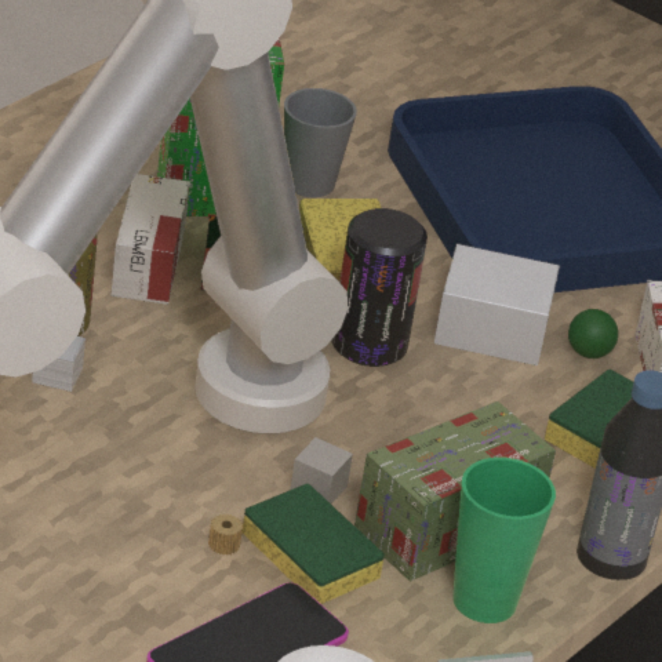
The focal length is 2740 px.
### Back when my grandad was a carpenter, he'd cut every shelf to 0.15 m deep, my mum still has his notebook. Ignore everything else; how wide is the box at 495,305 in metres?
The box at 495,305 measures 0.09 m across.

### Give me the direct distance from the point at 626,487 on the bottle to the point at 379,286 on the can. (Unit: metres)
From the point at 626,487 on the bottle to the point at 379,286 on the can it is 0.3 m.

